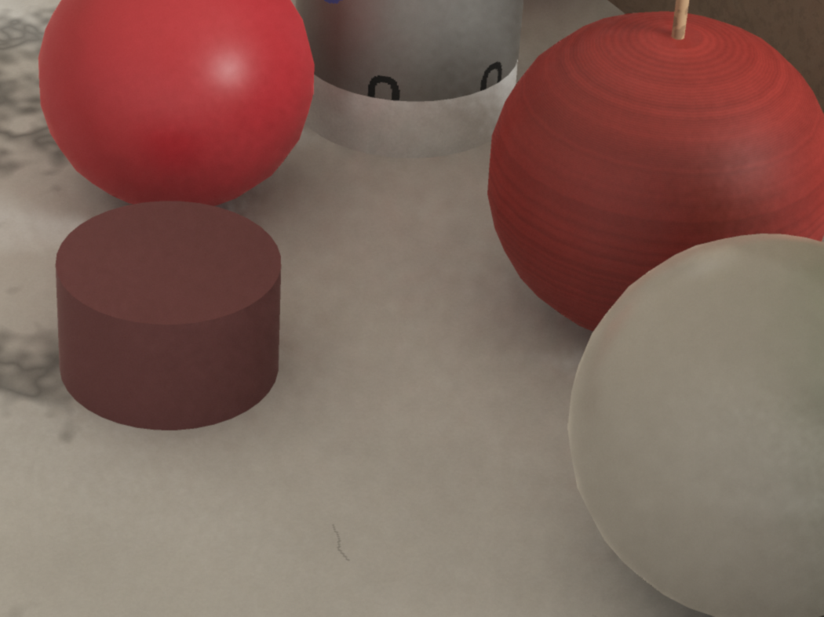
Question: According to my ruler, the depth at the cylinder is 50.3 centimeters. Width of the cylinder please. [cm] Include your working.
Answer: Distance = 50.3 cm, as given
Edge pixels: (57, 315), (279, 315)
Apparent size = 279 - 57 = 222 px
Focal length ~ 2340 px
True size = distance * apparent size / focal length = 50.3 * 222 / 2340 = 4.8 cm
